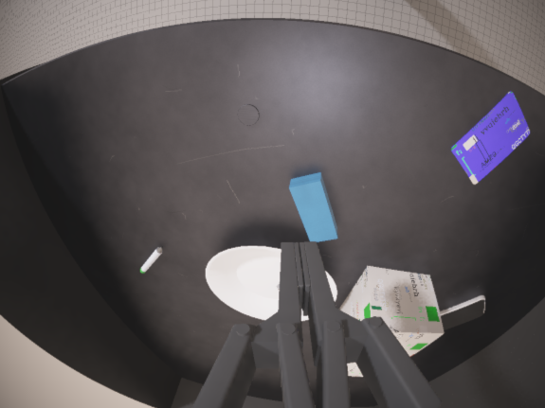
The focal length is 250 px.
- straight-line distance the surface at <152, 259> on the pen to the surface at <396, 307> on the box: 336 millimetres.
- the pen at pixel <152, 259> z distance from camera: 342 millimetres.
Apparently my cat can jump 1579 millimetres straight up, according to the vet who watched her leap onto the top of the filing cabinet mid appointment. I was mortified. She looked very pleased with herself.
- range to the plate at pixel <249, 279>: 330 millimetres.
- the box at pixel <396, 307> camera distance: 235 millimetres.
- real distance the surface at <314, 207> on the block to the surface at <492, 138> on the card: 185 millimetres.
